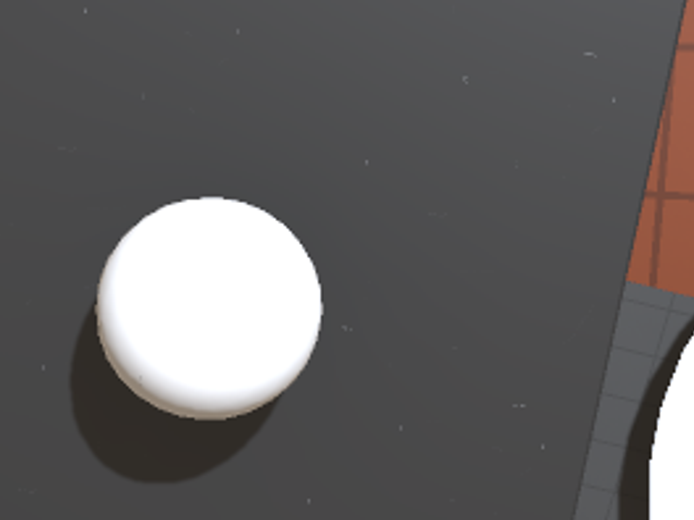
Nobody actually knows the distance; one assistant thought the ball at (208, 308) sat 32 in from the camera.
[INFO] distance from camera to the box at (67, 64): 11 in
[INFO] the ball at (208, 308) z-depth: 10 in
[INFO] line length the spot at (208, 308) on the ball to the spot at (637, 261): 4 in
